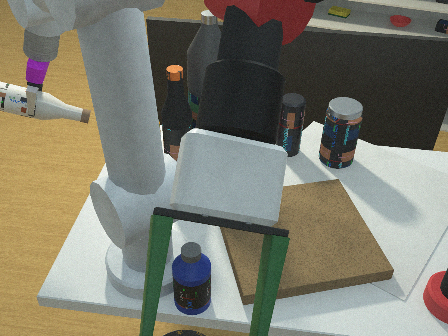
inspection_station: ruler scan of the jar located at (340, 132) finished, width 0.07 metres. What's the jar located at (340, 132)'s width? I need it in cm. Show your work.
Real size = 7.0 cm, as given
There's nothing to calculate: the width is 7.0 cm.
